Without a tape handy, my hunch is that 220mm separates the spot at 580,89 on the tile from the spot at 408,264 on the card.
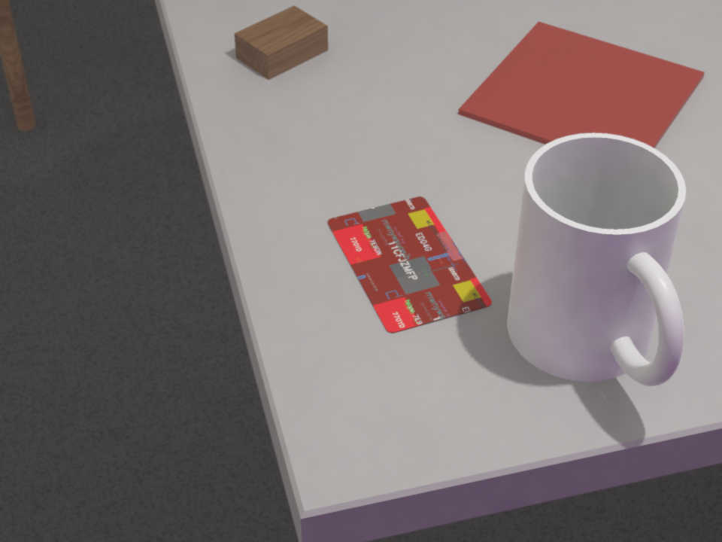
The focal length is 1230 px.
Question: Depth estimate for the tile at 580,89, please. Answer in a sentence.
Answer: In camera coordinates, the tile at 580,89 has a depth of 707mm.

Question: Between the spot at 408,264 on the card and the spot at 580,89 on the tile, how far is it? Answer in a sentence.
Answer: In the real scene, the spot at 580,89 on the tile and the spot at 408,264 on the card are separated by 177mm, point to point.

